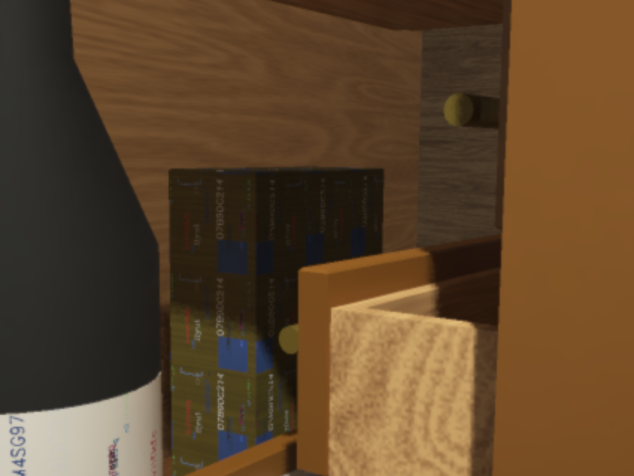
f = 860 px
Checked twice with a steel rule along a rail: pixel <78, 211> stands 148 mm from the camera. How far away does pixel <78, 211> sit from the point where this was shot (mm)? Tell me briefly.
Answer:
Seen from the camera, pixel <78, 211> lies at a depth of 148 mm.
